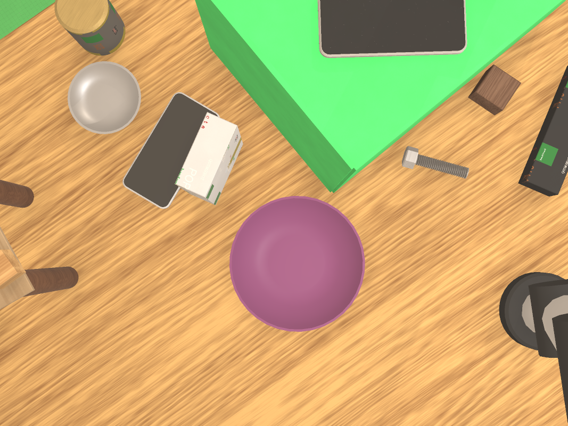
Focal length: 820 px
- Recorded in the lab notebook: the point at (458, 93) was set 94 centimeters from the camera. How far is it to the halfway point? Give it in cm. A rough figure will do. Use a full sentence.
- That comes to 47 centimeters.
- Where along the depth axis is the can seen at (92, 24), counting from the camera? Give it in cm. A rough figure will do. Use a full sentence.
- Measured from the camera, the can seen at (92, 24) is 84 centimeters away.
